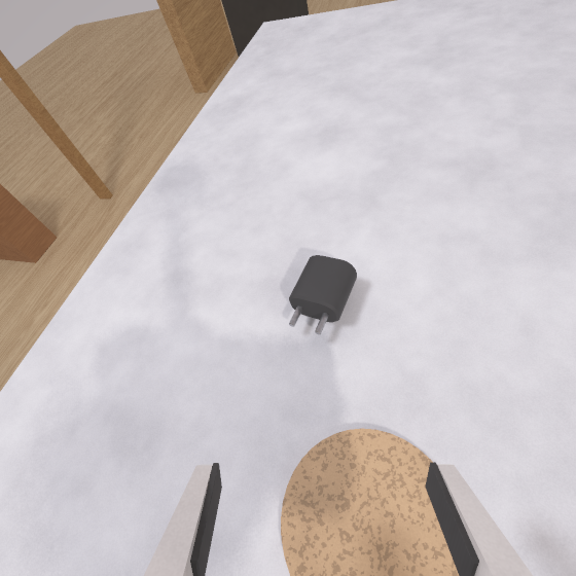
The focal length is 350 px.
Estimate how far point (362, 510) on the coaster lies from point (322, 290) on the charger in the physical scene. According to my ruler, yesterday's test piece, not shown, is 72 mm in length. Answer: 123 mm
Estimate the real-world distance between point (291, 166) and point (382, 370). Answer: 233 mm
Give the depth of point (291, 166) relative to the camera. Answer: 361 mm
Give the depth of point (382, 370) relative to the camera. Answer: 218 mm
